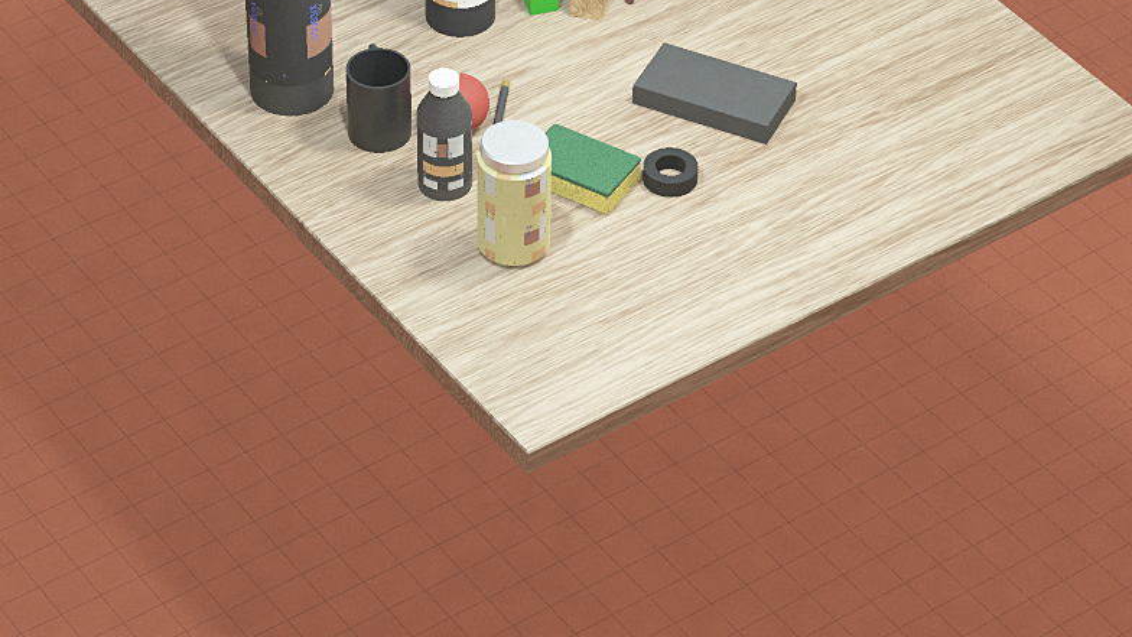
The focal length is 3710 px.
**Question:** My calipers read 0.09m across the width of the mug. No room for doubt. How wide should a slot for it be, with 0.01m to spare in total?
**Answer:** 0.1m

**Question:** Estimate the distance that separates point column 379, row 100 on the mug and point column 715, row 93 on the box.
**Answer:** 0.5m

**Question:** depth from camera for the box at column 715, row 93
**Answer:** 5.39m

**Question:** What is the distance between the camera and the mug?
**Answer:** 5.26m

